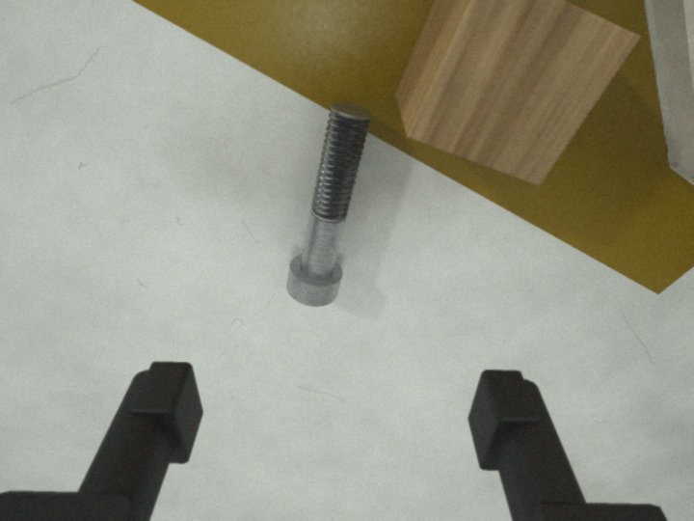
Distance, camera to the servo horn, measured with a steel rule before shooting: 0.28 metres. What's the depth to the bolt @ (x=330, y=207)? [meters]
Around 0.184 metres
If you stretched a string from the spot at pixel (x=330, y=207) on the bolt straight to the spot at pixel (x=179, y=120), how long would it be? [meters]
Around 0.07 metres
